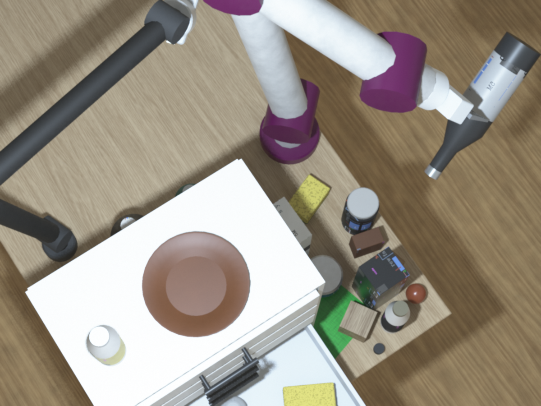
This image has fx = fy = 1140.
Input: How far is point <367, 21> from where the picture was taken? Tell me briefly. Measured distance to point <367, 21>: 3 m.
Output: It's 3 m, as stated.
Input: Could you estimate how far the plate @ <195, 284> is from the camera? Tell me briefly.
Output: It's 1.62 m away.
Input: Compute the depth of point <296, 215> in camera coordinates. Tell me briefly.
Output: The depth is 1.91 m.
